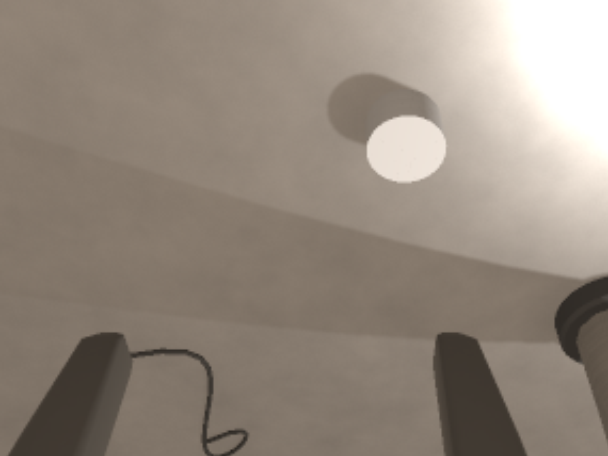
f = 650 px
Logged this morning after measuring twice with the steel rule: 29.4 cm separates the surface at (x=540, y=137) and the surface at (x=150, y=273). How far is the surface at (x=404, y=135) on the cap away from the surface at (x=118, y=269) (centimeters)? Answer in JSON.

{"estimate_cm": 24.8}

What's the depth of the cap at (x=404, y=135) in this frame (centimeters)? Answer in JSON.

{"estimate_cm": 36.6}

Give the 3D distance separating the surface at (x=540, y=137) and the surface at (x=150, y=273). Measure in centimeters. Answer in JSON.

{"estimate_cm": 29.4}

